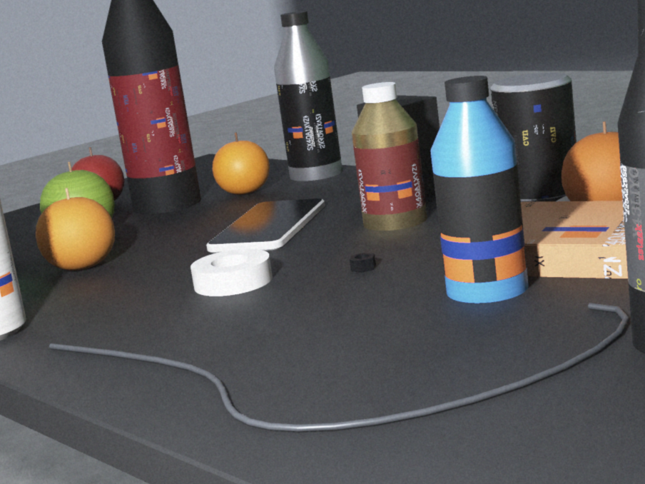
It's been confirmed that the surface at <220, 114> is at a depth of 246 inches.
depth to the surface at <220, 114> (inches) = 246
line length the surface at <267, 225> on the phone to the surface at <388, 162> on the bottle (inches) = 5
